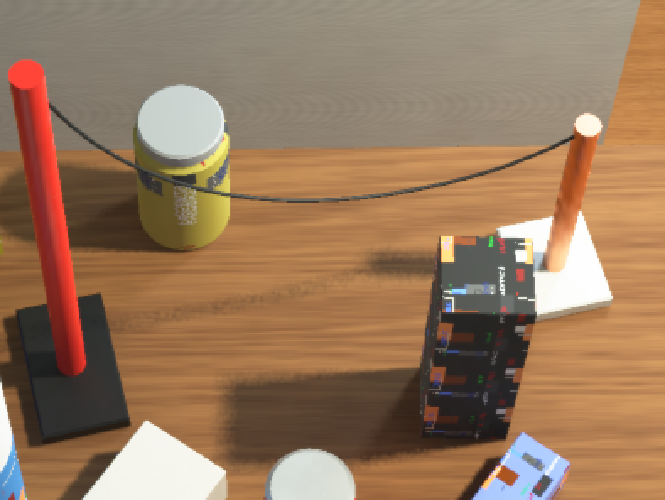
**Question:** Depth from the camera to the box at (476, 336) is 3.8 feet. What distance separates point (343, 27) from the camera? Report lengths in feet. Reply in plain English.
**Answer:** It's 5.5 feet away.

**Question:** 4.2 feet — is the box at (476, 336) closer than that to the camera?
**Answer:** yep

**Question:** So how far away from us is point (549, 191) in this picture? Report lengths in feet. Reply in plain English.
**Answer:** That's 4.5 feet.

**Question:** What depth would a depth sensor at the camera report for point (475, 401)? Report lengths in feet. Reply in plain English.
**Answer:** 4 feet from the camera.

